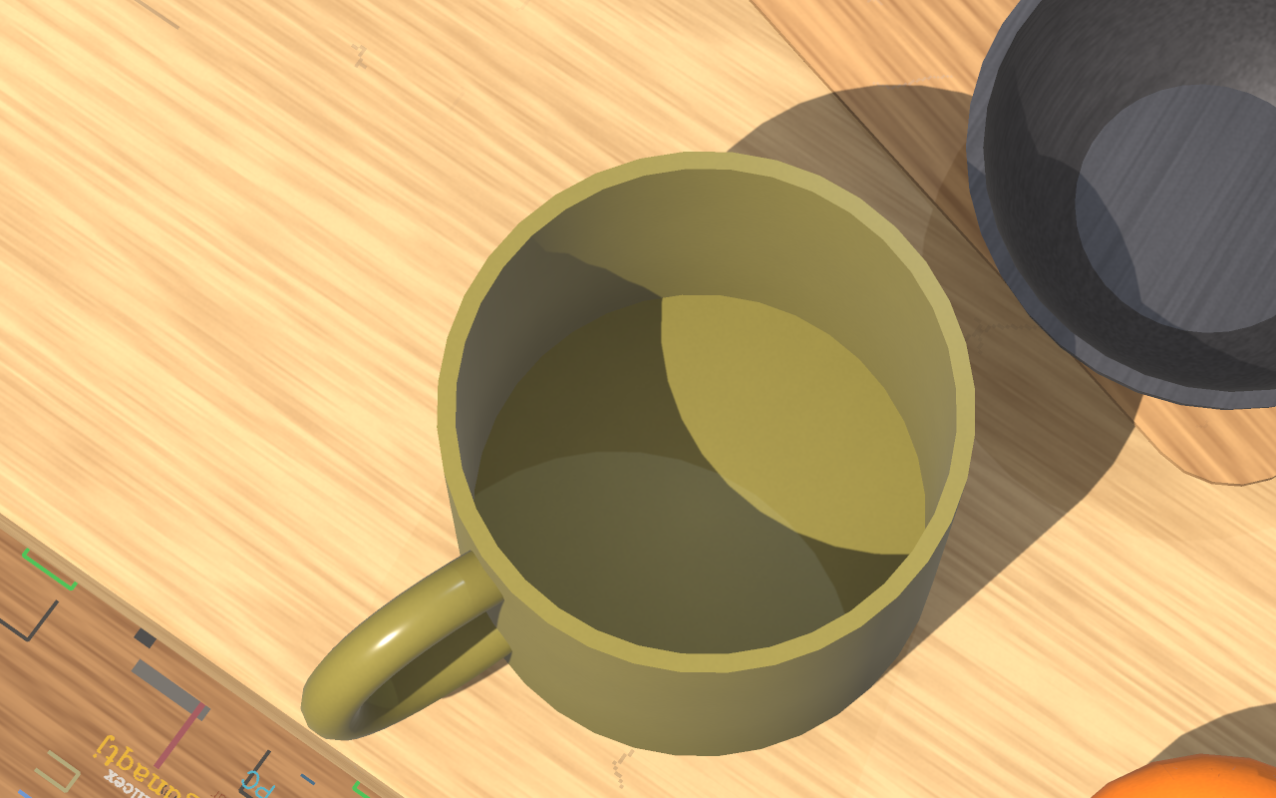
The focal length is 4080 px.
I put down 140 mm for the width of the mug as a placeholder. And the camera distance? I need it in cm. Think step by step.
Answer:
Actual size ≈ 9.1 cm
Edges: (437, 401), (925, 602)
Size in pixels = √((925 - 437)² + (602 - 401)²) = 528 px
Depth = focal length × actual size / size in pixels = 4080 × 9.1 / 528 = 70.3 cm
